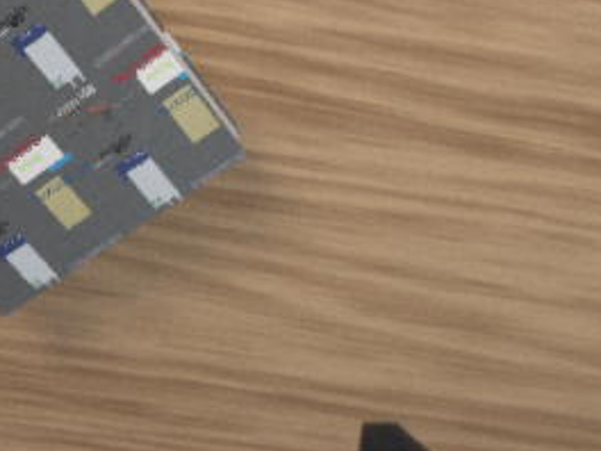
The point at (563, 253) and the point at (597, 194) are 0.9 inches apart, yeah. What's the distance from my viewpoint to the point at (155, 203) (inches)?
Depth: 11.1 inches.
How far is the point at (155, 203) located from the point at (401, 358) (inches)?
It comes to 4.5 inches.
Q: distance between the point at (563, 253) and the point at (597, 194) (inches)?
It comes to 0.9 inches.
